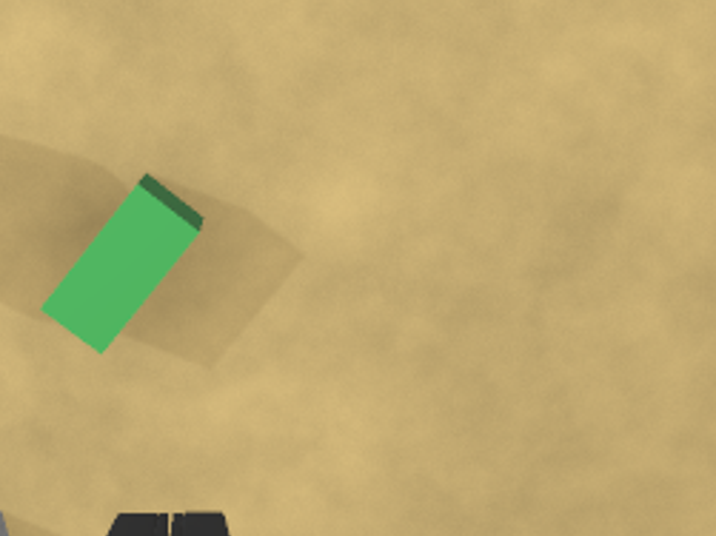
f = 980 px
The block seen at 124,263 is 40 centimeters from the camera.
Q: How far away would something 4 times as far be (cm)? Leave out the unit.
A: 160
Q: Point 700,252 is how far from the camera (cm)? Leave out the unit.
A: 46.4
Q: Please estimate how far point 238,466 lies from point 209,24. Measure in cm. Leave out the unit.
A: 20.5
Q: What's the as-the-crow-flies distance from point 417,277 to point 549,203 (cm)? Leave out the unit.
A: 6.7
